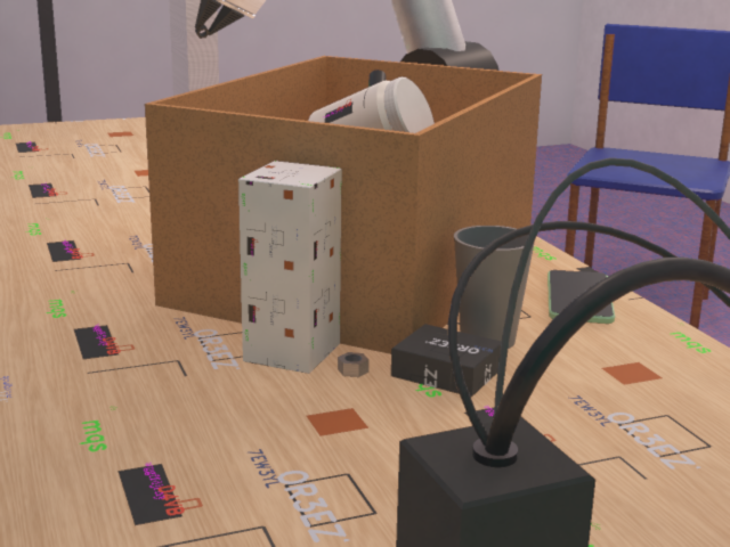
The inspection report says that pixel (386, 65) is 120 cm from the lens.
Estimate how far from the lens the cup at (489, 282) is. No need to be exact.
The depth of the cup at (489, 282) is 88 cm.
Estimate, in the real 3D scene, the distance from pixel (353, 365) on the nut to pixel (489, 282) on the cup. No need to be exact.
From pixel (353, 365) on the nut to pixel (489, 282) on the cup it is 14 cm.
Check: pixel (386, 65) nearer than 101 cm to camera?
Nope
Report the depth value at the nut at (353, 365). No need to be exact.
Relative to the camera, the nut at (353, 365) sits at a depth of 86 cm.
